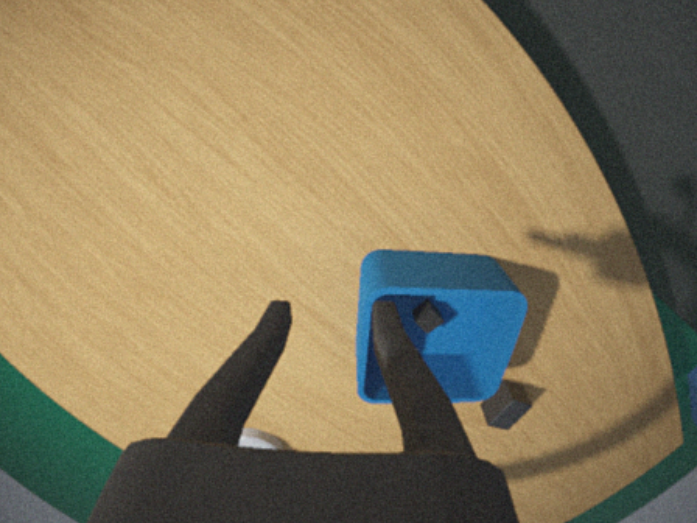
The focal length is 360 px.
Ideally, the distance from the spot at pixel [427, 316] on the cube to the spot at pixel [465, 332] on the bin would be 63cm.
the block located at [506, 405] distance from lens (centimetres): 40.5
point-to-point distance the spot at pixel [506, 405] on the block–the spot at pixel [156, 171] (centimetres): 48.6
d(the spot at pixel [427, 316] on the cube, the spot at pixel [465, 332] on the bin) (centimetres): 7.2
